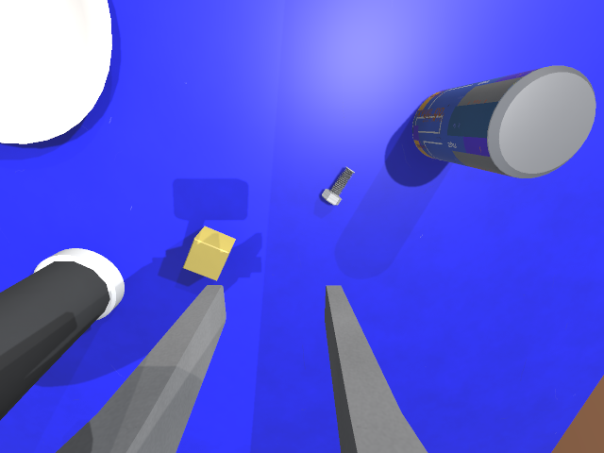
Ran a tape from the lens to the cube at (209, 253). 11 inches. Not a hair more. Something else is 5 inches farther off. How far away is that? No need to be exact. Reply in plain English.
That would be 16 inches.
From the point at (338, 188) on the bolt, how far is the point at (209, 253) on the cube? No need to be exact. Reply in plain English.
The vector from the point at (338, 188) on the bolt to the point at (209, 253) on the cube has a length of 6 inches.
